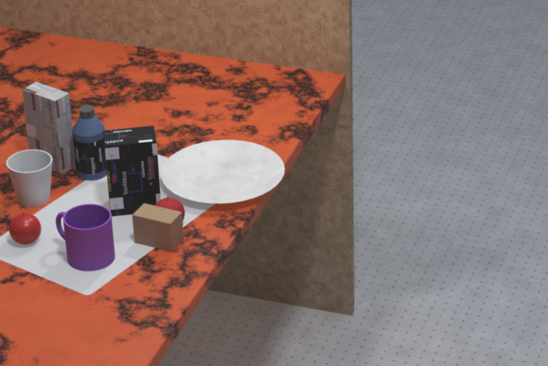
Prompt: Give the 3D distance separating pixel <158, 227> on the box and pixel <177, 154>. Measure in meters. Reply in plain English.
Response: Close to 0.32 meters.

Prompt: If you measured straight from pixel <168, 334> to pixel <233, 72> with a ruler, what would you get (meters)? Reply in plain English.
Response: roughly 0.99 meters

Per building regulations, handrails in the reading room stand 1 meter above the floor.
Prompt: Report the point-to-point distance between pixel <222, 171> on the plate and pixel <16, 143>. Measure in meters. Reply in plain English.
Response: Roughly 0.46 meters in a straight line.

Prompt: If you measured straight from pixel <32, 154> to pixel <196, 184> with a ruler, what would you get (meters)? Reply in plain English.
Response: Close to 0.33 meters.

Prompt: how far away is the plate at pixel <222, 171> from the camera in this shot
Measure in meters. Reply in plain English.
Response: Close to 3.62 meters.

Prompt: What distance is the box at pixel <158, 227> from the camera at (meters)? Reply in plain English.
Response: Depth: 3.37 meters.

